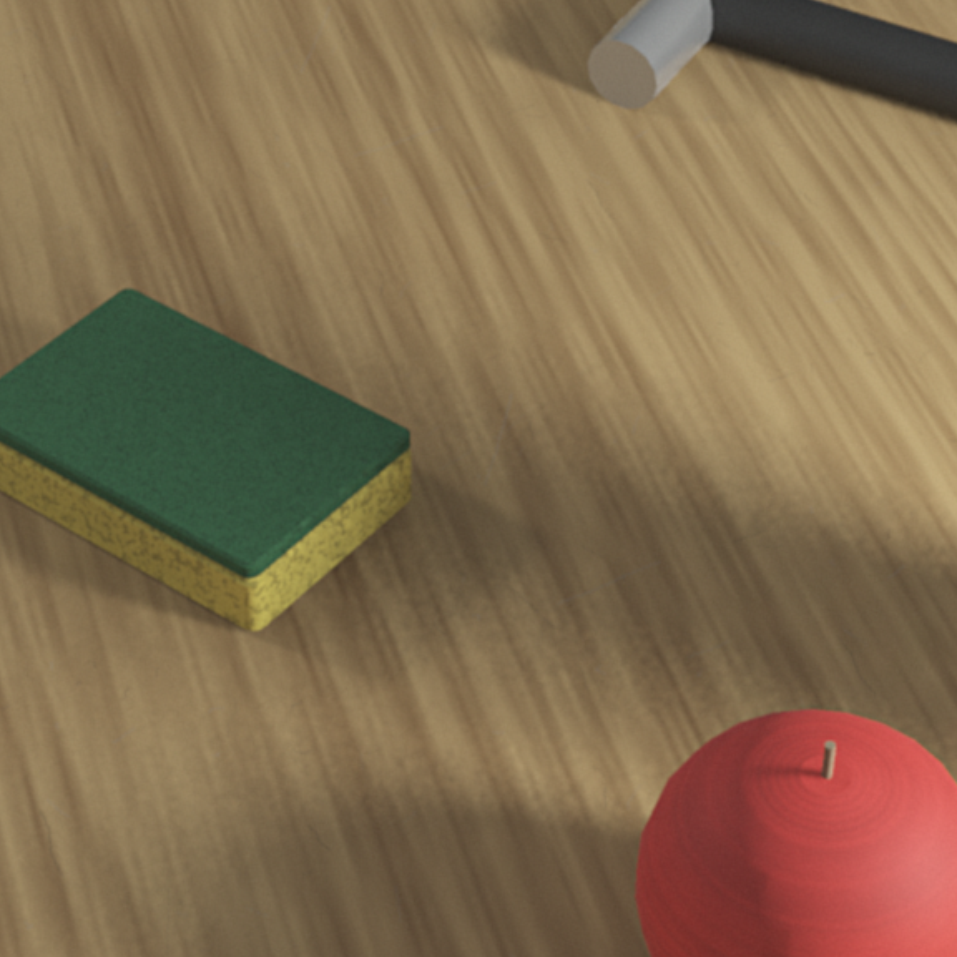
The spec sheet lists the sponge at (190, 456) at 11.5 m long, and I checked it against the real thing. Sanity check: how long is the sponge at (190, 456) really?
I think there's been a mix-up: it looks like 11.5 cm, not 11.5 m.
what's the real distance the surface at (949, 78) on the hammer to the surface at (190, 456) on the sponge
31.5 cm
